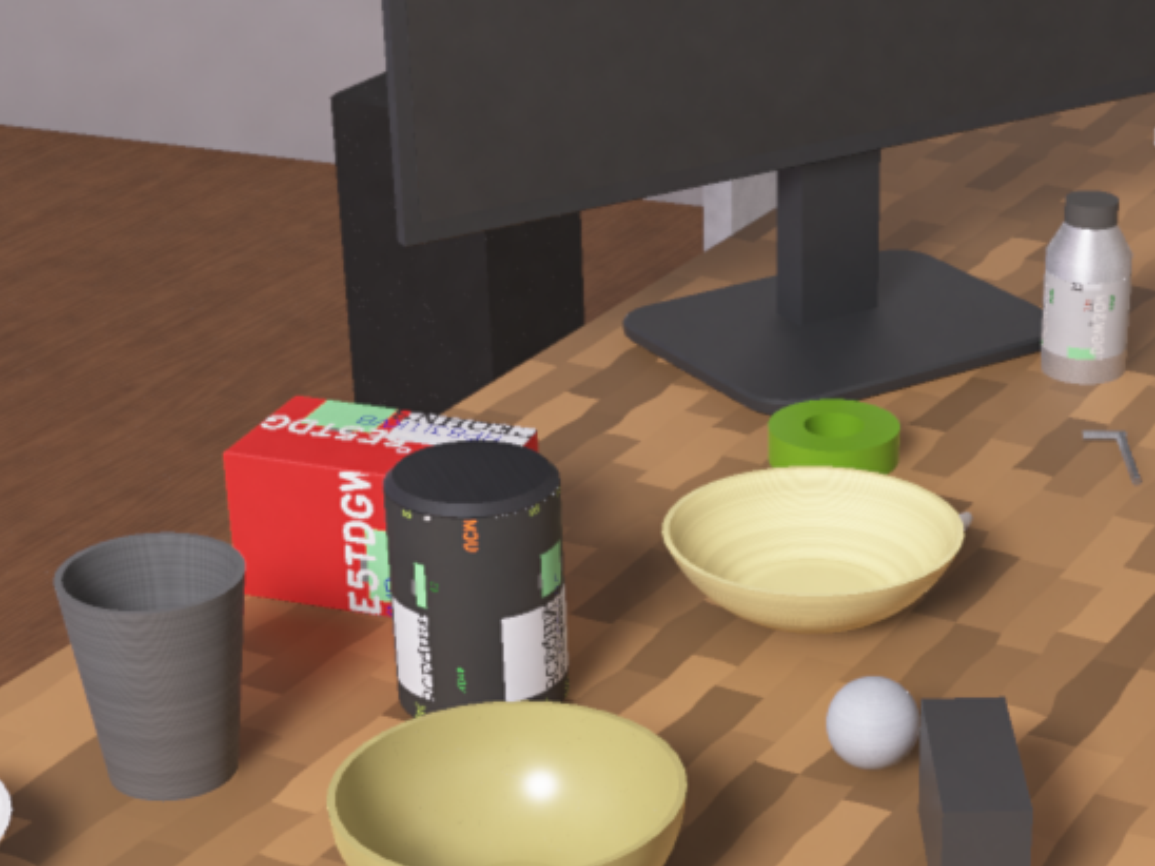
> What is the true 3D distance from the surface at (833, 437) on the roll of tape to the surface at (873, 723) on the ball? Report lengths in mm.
322
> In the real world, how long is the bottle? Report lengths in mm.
107
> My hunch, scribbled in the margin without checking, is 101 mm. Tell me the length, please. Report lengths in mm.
107
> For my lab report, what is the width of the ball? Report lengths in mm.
38
